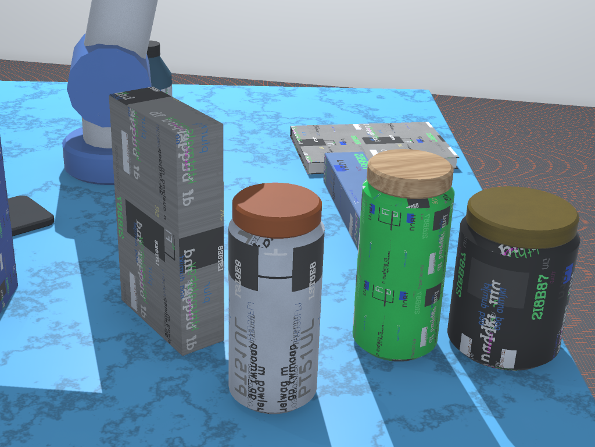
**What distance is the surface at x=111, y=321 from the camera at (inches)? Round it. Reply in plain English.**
Roughly 29 in from the viewpoint.

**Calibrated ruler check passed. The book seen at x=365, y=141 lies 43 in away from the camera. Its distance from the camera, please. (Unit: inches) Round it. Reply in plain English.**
43 in from the camera.

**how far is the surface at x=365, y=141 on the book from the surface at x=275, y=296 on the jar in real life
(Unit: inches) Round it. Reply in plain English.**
I get 21 in.

